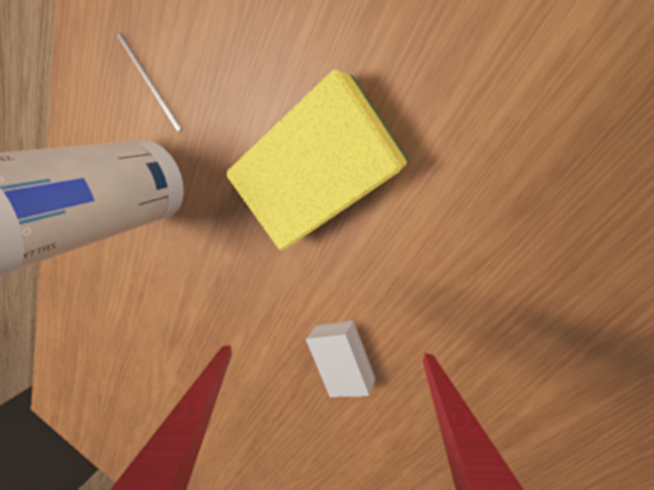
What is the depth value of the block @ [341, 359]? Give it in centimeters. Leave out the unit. 24.5
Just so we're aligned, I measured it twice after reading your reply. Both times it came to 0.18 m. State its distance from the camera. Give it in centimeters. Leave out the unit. 18
